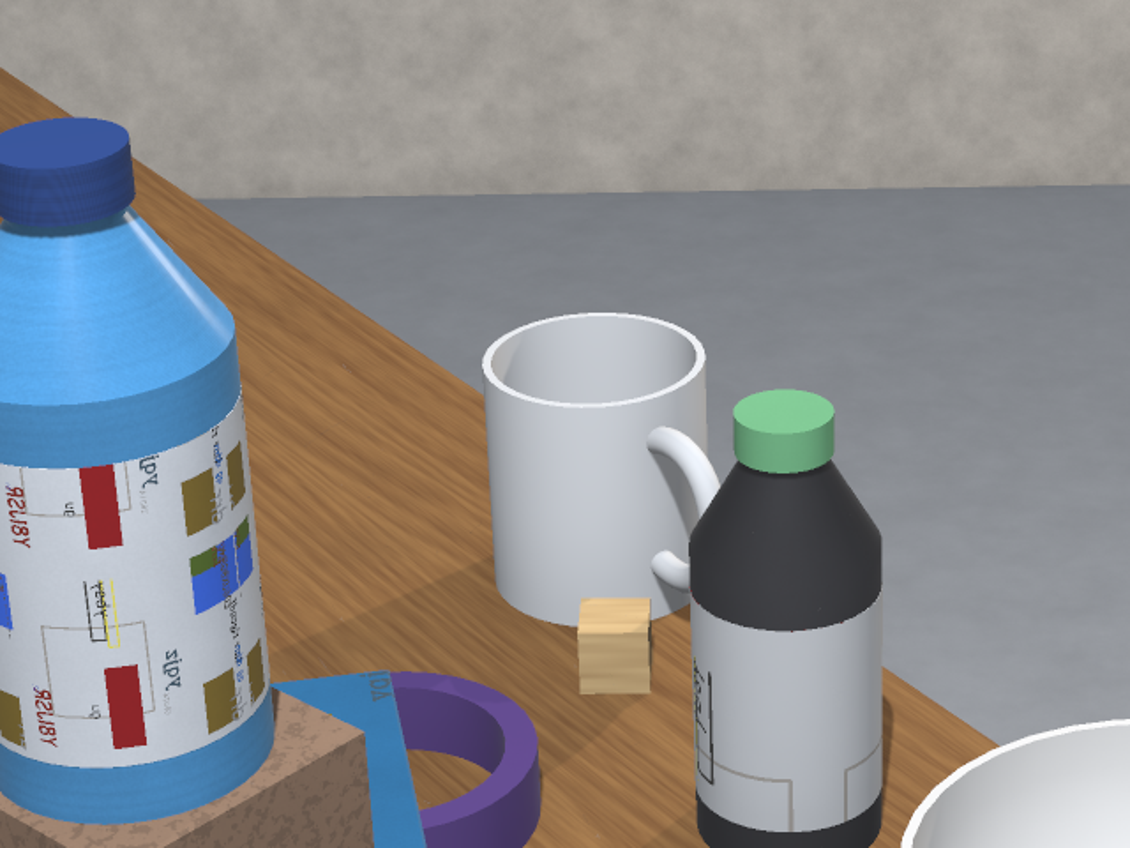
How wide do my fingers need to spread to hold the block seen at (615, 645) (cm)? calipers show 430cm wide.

430cm can't be right. It looks like about 2.5cm.

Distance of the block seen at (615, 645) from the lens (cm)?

around 105.6cm

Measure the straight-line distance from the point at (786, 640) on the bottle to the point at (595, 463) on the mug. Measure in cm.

around 16.7cm

